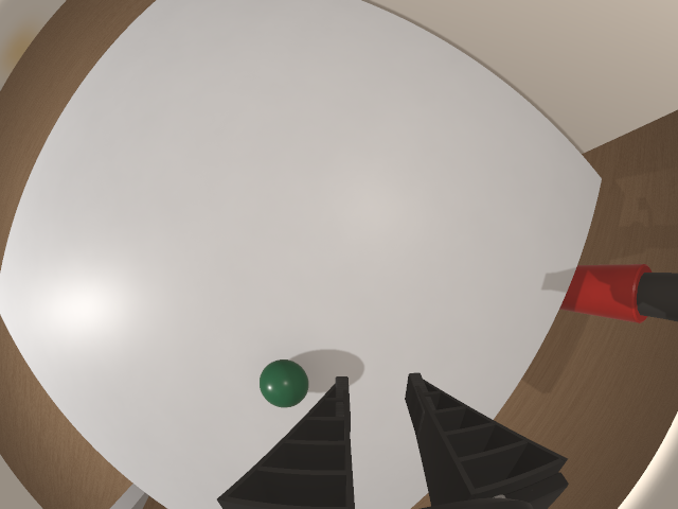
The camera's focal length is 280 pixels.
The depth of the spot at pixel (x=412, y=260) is 24.8 cm.
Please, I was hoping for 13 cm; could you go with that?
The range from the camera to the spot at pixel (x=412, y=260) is 24.8 cm.
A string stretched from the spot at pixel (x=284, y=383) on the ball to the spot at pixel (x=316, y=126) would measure 23 cm.
